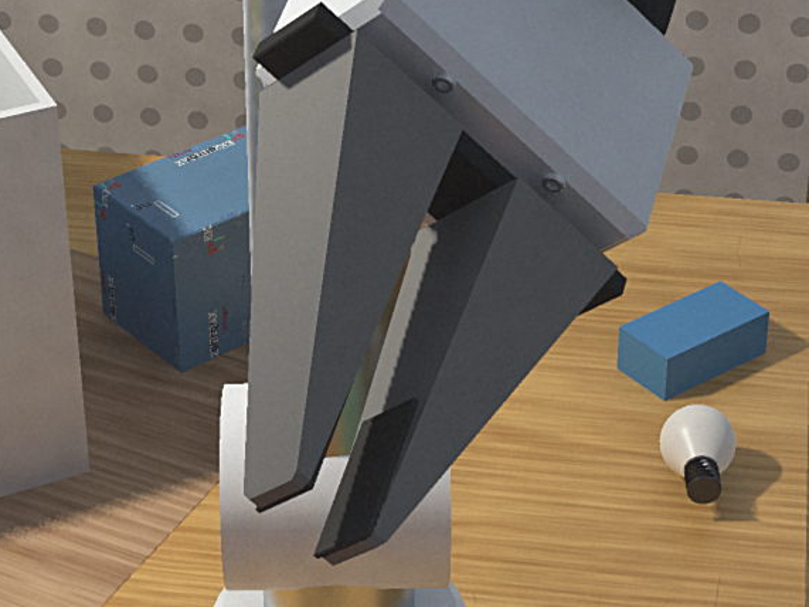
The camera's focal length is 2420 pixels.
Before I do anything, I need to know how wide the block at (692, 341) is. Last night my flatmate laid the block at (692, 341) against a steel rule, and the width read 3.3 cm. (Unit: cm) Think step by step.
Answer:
Real size = 3.3 cm (from the question)
No estimate is needed, so the answer is 3.3 cm.
